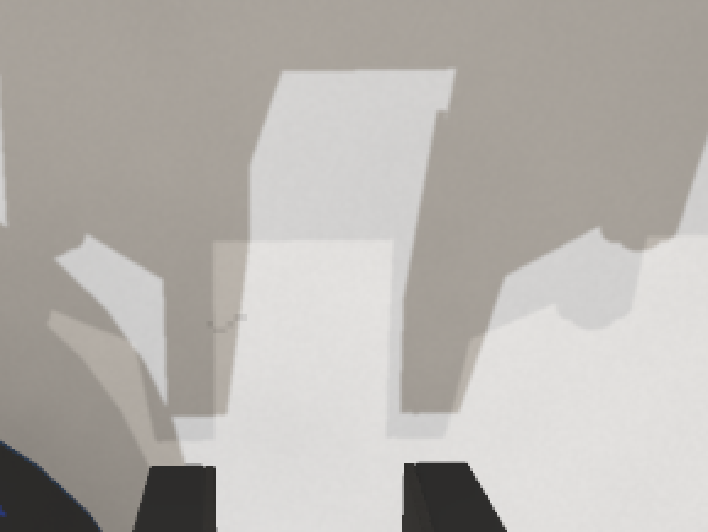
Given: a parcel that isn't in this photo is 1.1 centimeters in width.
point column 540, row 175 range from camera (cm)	16.7
